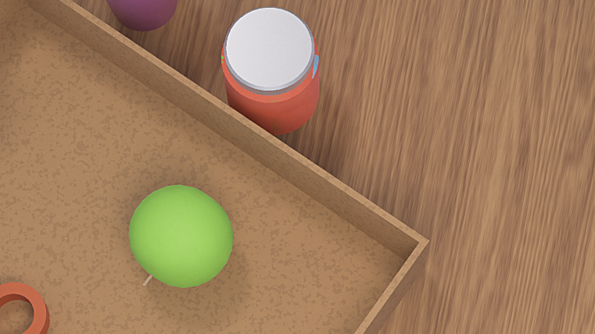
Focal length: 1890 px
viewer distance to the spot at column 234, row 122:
1.4 metres
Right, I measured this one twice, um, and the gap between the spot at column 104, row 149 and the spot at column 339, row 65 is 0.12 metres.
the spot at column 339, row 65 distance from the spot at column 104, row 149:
0.12 metres
